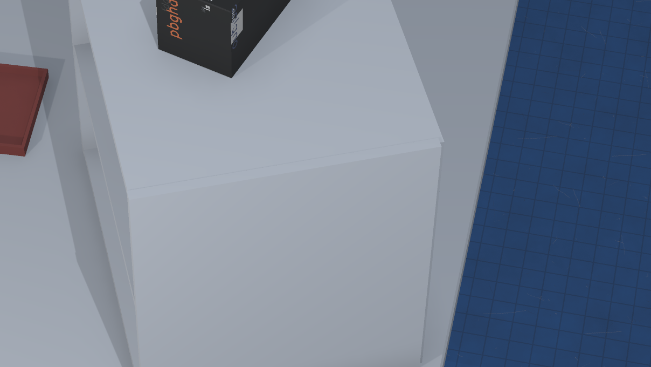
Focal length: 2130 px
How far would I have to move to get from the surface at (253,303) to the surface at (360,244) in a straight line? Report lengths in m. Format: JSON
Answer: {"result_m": 0.1}
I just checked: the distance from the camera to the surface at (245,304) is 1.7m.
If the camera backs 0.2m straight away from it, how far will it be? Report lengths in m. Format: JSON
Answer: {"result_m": 1.9}
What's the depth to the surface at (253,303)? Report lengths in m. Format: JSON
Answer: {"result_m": 1.7}
